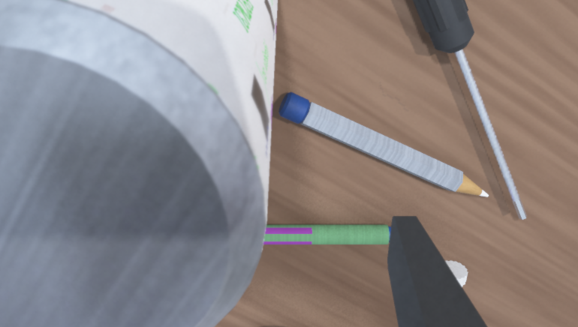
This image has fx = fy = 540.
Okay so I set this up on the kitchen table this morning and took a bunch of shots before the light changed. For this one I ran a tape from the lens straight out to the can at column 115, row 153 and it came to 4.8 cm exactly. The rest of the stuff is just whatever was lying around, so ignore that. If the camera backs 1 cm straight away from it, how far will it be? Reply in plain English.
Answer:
Going by the figure you gave, it's 5.8 cm.
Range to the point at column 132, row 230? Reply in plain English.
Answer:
The camera is 5.2 cm from the point at column 132, row 230.
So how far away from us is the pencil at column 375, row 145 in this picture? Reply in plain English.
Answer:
16.7 cm.
